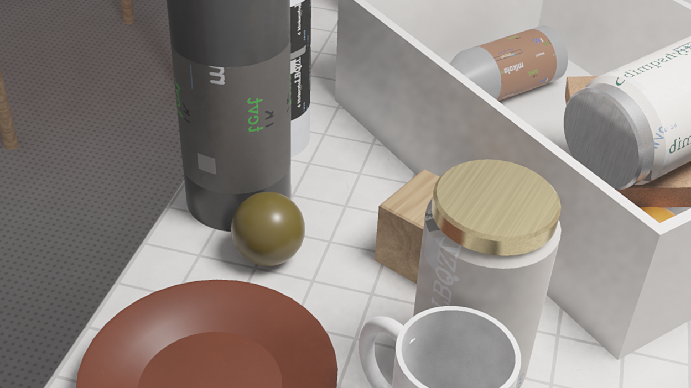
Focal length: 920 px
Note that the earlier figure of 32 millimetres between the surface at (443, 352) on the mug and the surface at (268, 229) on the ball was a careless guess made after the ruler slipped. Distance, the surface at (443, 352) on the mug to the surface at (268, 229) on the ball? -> 176 millimetres
